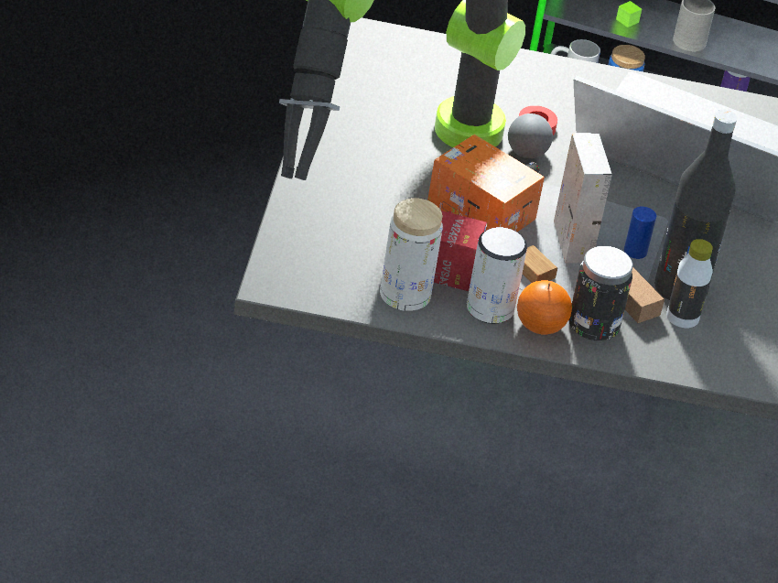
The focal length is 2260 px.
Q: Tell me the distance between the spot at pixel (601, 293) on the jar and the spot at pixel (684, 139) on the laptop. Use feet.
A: 1 foot
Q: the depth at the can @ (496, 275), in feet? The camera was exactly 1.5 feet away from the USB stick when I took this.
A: 10 feet
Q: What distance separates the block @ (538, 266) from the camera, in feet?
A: 10 feet
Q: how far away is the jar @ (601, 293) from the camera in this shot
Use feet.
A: 10 feet
